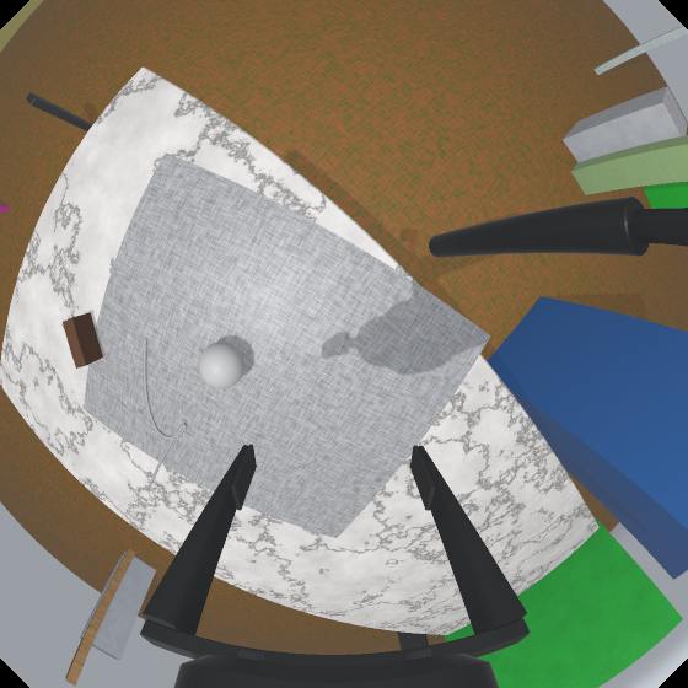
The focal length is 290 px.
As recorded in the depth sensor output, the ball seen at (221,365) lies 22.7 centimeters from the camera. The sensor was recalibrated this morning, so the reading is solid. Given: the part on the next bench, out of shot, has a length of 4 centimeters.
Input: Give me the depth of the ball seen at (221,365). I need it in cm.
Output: 22.7
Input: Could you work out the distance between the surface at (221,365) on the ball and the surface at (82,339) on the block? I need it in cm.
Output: 18.2
